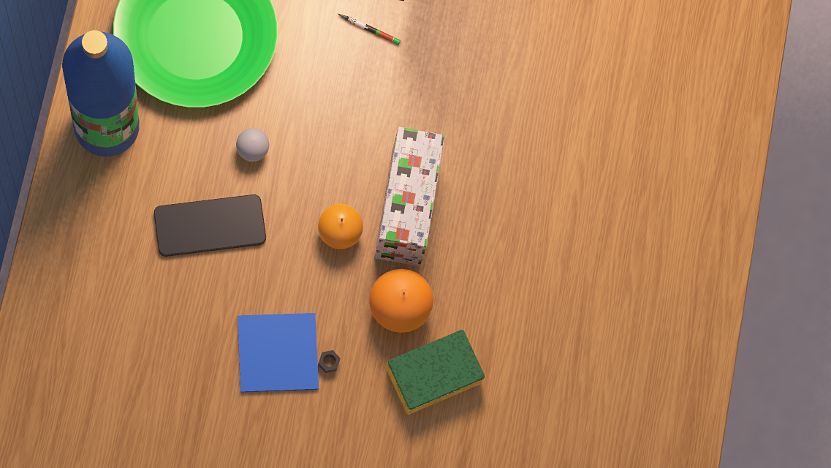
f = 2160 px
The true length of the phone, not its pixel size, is 14cm.
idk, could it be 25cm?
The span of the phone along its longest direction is 14cm.
